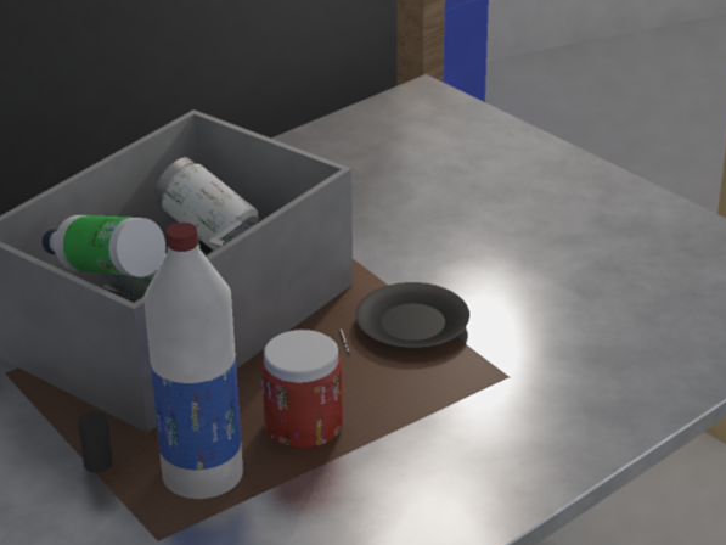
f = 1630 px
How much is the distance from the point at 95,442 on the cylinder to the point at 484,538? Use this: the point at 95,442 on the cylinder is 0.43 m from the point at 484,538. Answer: 0.43 m.
